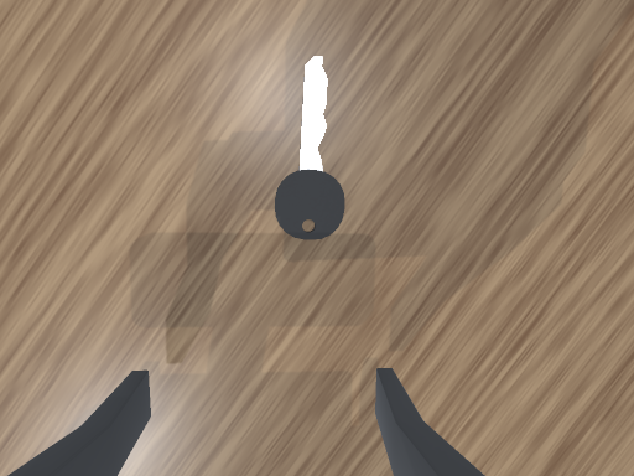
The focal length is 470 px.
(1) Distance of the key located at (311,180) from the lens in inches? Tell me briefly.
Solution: 5.6 inches or so.
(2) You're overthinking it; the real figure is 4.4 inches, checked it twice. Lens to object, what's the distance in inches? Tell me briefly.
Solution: It's 4.4 inches away.
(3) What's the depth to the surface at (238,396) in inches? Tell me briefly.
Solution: Depth: 4.7 inches.
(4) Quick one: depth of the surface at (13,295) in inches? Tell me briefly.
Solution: Depth: 4.4 inches.
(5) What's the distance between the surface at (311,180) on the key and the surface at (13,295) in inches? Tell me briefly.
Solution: 3 inches
